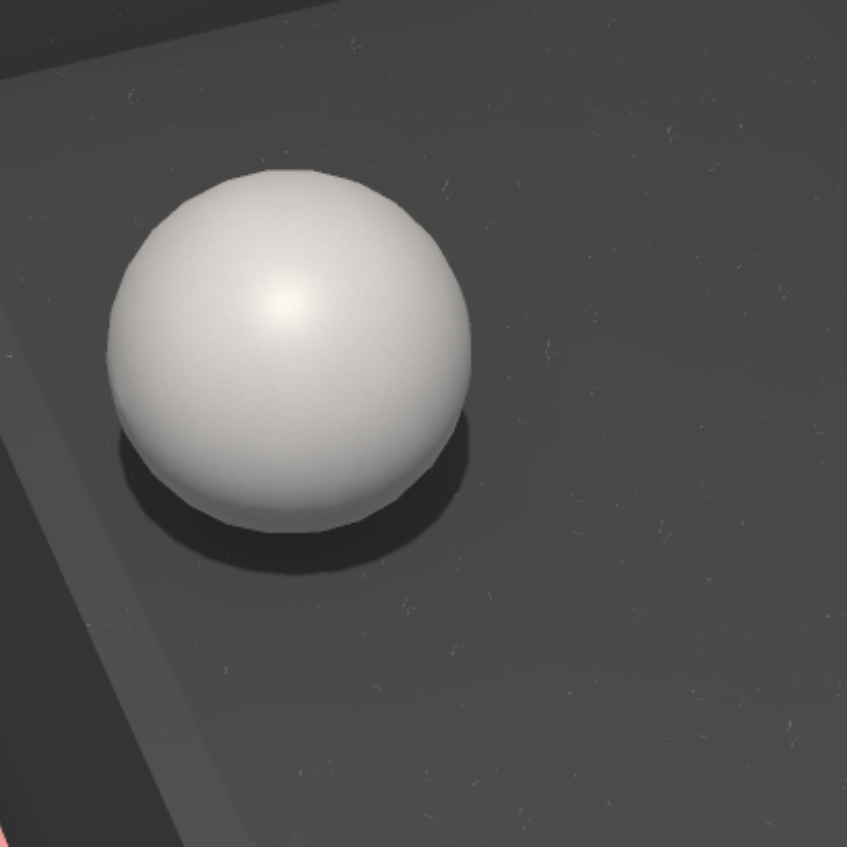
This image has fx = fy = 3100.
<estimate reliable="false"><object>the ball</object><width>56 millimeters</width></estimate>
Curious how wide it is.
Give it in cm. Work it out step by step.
Distance ≈ 55.6 cm
Edge pixels: (108, 351), (469, 351)
Apparent size = 469 - 108 = 361 px
True size = distance · apparent size / focal length = 55.6 · 361 / 3100 = 6.5 cm
